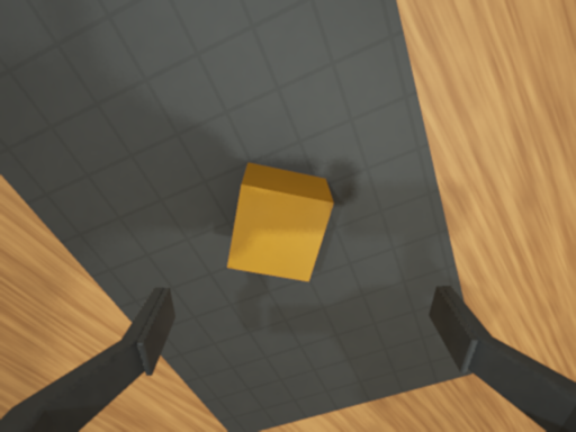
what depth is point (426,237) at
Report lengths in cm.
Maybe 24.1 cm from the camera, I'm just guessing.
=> about 23 cm
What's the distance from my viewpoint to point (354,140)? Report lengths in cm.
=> about 19.7 cm
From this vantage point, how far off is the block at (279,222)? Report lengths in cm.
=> about 18 cm
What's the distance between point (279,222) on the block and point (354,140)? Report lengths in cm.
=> about 6.9 cm
